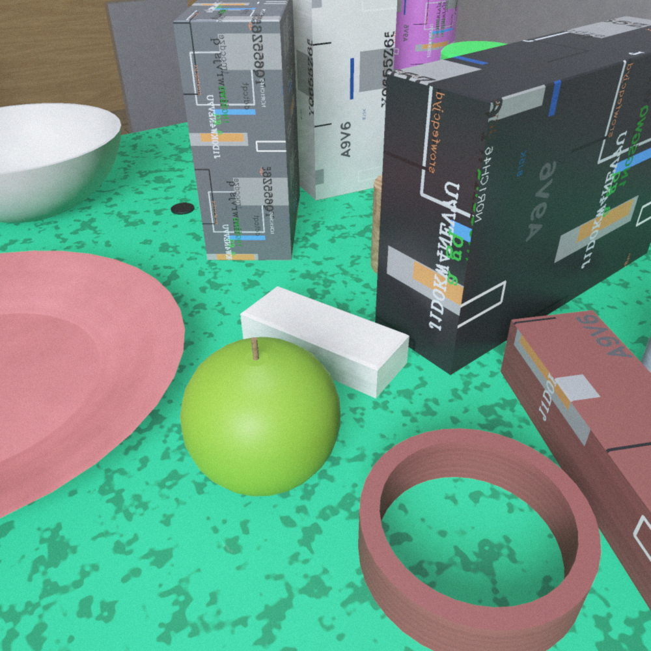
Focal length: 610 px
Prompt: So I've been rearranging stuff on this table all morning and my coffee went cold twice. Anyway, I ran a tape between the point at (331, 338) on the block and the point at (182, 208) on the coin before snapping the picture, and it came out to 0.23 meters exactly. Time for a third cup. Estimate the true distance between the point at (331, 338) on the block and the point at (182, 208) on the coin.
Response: 0.23 meters

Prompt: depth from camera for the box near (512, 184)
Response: about 0.28 meters

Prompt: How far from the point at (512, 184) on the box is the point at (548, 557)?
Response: about 0.16 meters

